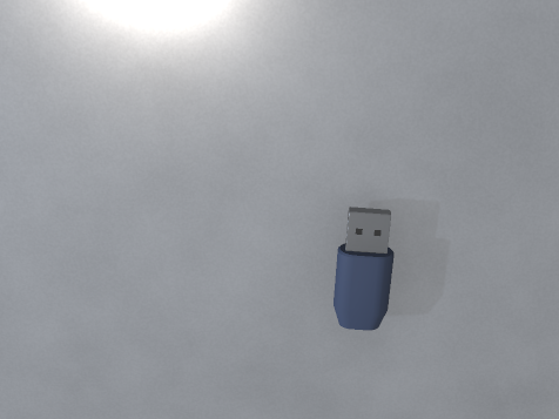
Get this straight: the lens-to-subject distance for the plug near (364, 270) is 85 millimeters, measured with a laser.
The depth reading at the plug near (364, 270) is 85 millimeters.
